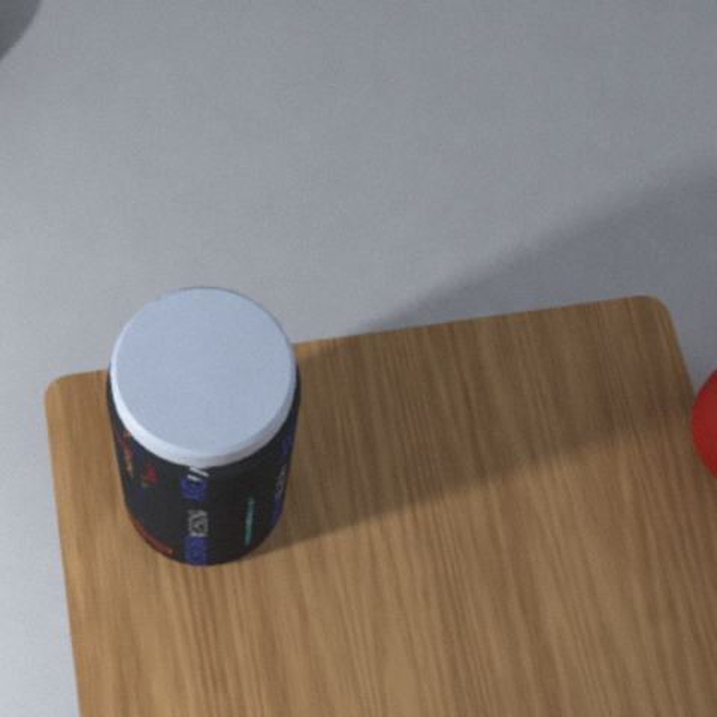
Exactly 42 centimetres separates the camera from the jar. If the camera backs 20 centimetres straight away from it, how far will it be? 62 centimetres
